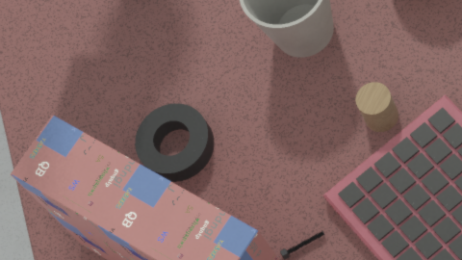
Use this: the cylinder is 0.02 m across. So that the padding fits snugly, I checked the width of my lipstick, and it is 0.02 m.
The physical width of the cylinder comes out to 0.02 m.
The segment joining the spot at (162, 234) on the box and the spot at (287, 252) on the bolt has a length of 0.12 m.
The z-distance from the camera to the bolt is 1.01 m.
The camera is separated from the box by 0.91 m.
